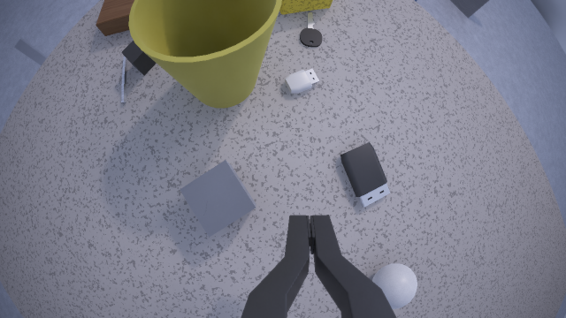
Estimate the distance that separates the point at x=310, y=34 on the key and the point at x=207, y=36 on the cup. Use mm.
I get 103 mm.

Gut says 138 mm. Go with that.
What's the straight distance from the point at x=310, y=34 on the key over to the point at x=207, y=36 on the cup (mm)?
Around 103 mm, point to point.

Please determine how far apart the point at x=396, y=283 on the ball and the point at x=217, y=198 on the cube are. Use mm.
The distance is about 156 mm.

